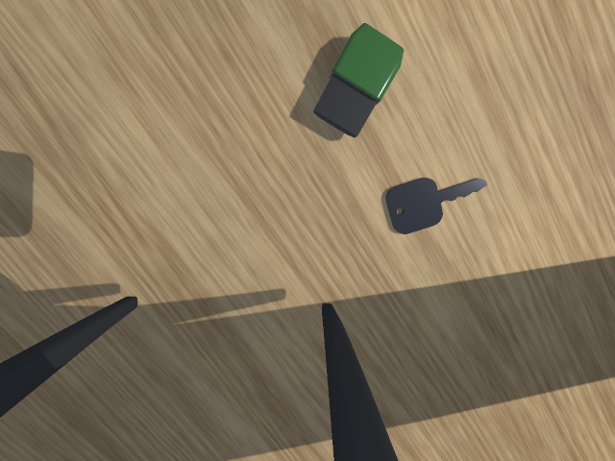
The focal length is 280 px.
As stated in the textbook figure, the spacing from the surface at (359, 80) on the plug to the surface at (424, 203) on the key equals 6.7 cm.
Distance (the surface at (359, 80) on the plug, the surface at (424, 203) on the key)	6.7 cm
